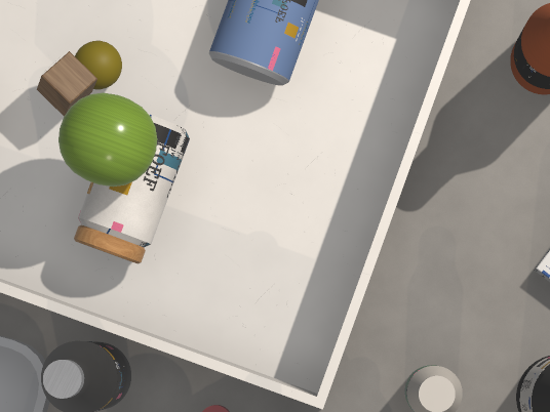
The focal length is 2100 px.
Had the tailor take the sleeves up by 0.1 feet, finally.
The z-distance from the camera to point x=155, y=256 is 6.1 feet.
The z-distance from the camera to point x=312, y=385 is 6 feet.
